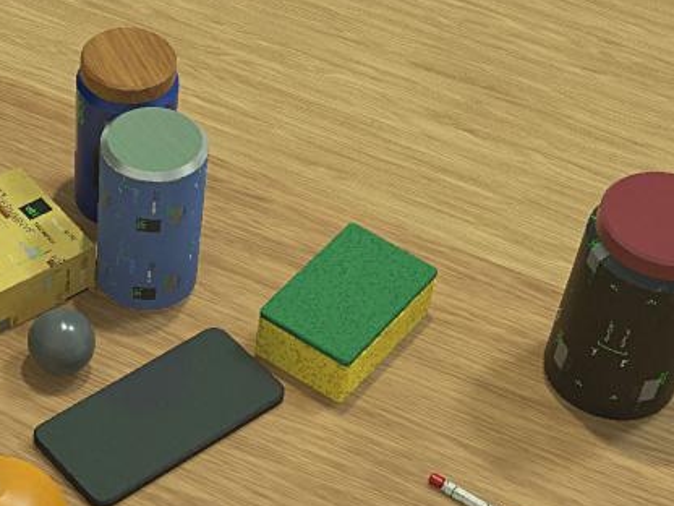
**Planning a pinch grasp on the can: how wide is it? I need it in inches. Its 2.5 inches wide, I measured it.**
2.5 inches

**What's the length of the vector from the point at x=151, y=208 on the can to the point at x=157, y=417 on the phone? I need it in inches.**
It comes to 5.1 inches.

